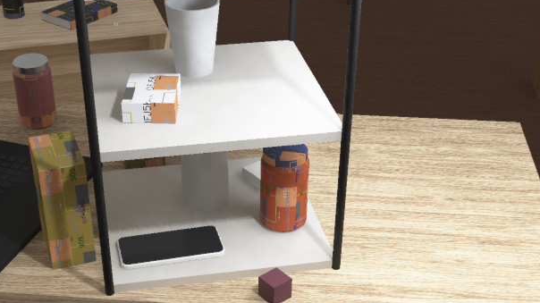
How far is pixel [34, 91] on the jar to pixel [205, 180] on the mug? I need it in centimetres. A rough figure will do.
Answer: 42 cm.
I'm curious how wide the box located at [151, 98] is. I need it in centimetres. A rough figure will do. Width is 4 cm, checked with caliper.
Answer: 4 cm.
